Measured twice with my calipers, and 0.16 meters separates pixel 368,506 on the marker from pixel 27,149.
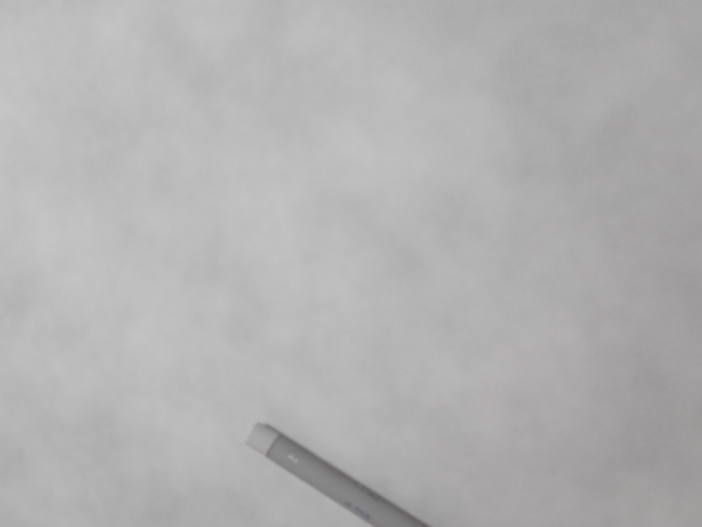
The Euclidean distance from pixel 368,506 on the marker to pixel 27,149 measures 0.16 meters.
